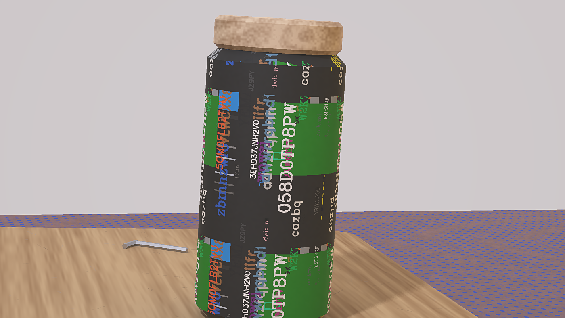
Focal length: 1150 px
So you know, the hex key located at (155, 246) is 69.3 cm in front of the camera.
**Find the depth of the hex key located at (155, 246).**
69.3 cm

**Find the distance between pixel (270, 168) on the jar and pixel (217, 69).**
5.2 cm

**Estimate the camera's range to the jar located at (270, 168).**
51.6 cm

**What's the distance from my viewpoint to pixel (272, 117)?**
51.3 cm

